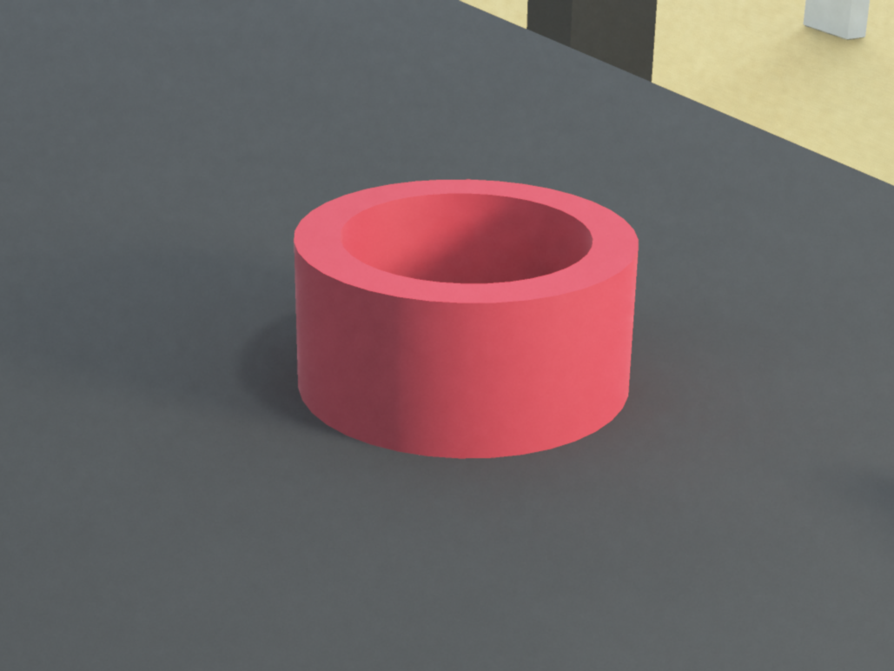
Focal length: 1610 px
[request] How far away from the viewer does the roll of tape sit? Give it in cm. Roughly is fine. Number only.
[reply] 44
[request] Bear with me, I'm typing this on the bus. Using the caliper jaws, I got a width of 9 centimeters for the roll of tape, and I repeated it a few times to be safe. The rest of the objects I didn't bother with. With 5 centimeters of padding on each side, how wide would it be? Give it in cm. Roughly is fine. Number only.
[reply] 19
